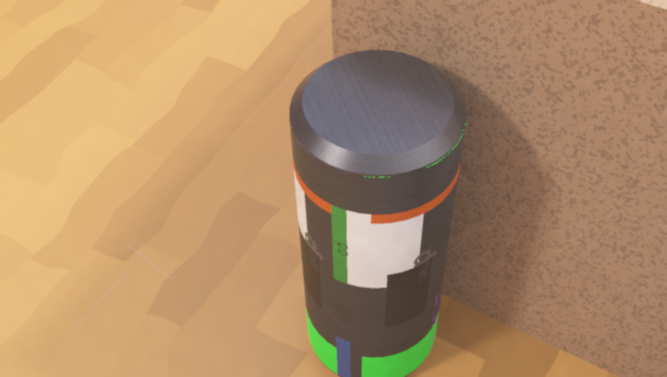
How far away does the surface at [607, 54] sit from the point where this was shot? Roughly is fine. 0.23 m
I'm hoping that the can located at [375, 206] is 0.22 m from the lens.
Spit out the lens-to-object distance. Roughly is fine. 0.24 m
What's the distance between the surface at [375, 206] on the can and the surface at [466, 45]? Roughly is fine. 0.06 m
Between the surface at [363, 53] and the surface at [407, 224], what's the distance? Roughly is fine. 0.06 m
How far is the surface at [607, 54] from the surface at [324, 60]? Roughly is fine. 0.25 m
